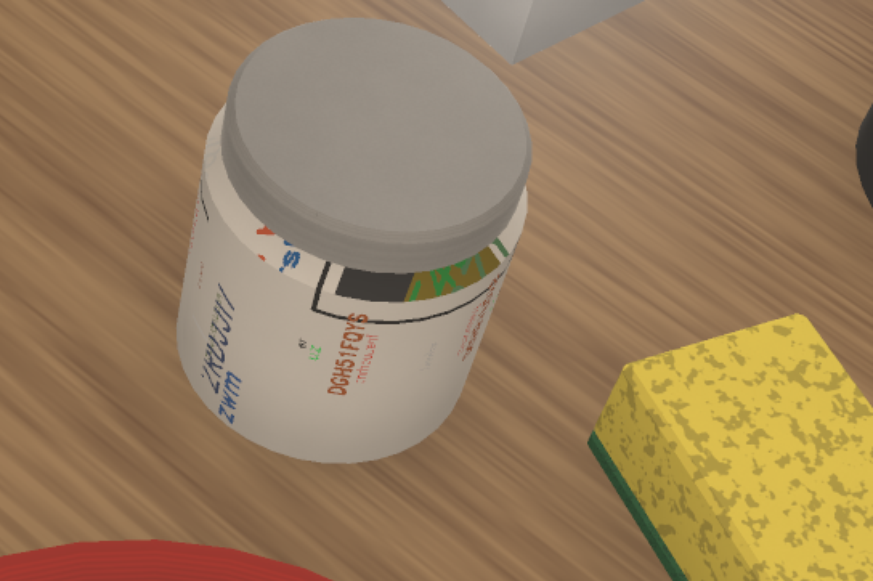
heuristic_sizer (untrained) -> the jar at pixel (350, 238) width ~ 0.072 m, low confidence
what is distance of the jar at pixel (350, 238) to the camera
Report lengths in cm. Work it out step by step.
Actual size ≈ 8.2 cm
Edge pixels: (194, 215), (507, 267)
Size in the image = √((507 − 194)² + (267 − 215)²) = 317 px
Focal length ≈ 1820 px
Depth = focal length × actual size / size in the image = 1820 × 8.2 / 317 = 47.1 cm
